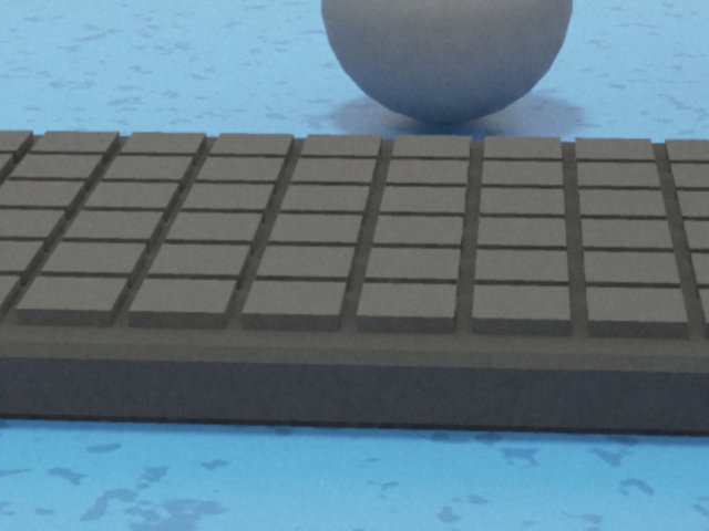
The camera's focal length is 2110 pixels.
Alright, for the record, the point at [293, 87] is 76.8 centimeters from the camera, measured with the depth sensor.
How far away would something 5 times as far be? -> It works out to 384 centimeters.
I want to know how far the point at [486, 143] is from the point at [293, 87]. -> Straight line: 17.1 centimeters.
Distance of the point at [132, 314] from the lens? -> The camera is 48.1 centimeters from the point at [132, 314].
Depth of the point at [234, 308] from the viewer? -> It's 49.3 centimeters away.
